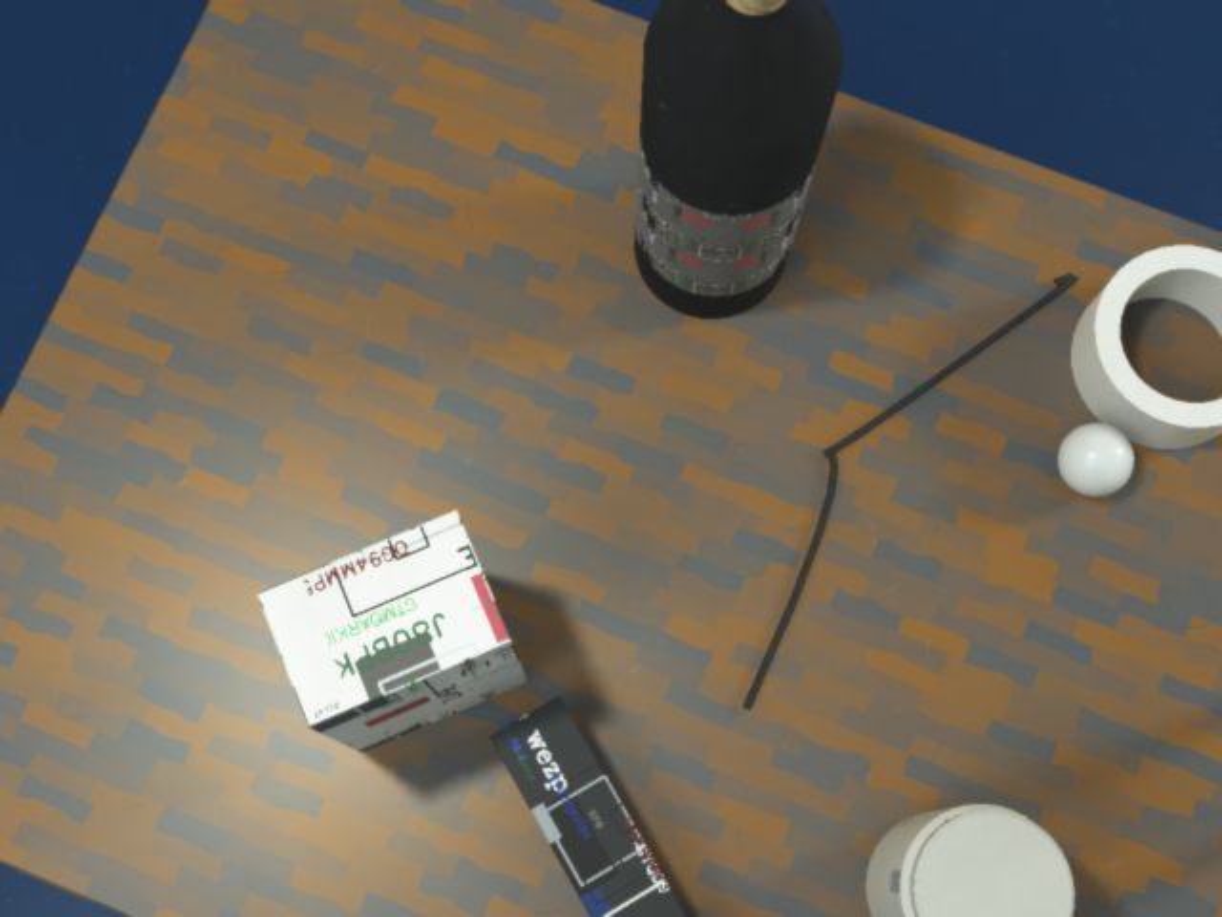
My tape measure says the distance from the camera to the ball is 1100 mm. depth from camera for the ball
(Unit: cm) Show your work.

Distance = 110.0 cm (given)
Answer: 110.0 cm
